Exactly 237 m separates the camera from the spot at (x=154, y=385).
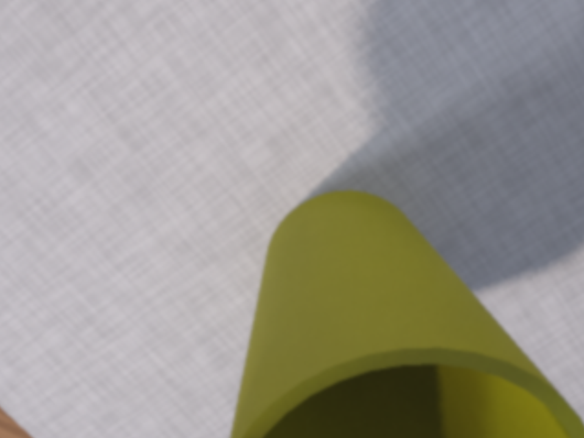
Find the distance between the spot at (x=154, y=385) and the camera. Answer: 237 m can't be right. It looks like about 237 millimeters.
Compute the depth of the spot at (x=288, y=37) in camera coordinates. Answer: 198 millimeters
